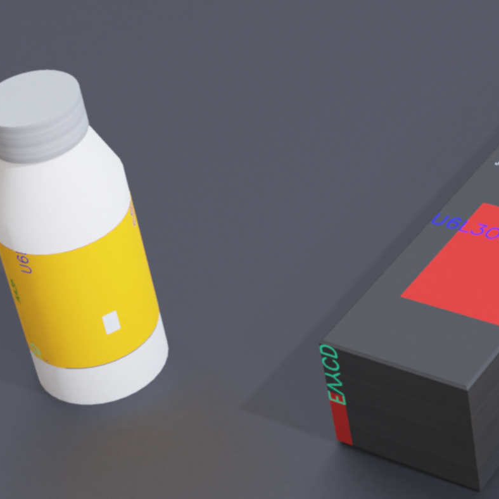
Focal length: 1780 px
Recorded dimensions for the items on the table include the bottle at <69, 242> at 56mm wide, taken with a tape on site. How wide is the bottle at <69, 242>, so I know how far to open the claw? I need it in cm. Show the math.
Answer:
Actual size = 5.6 cm (your figure)
So the width is 5.6 cm.
